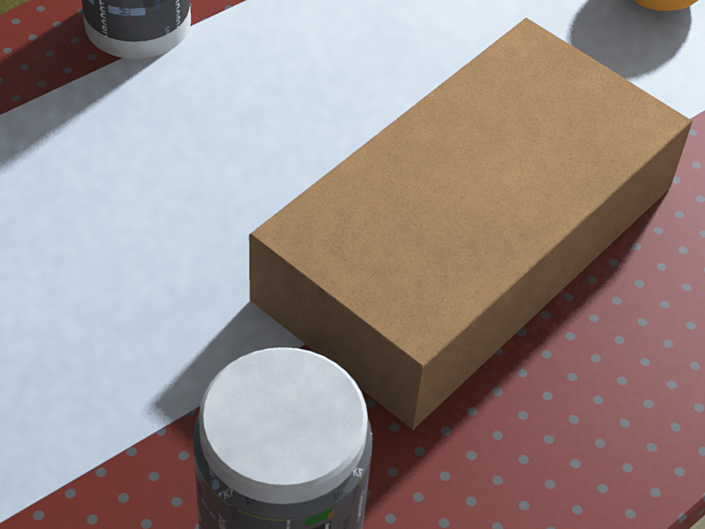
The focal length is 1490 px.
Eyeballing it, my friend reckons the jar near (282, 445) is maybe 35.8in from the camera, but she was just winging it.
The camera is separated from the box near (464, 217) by 32in.
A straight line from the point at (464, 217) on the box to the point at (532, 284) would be 2in long.
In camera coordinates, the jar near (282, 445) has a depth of 25.3in.
